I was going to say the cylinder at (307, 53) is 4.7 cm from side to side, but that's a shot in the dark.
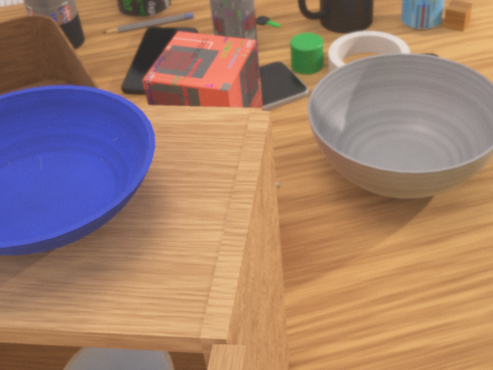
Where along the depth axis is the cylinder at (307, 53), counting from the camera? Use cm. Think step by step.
Real span ≈ 3.8 cm
Edge pixels: (290, 53), (323, 53)
Span in the image = 323 - 290 = 33 px
Focal length ≈ 730 px
Depth = focal length × real span / span in the image = 730 × 3.8 / 33 = 84.1 cm
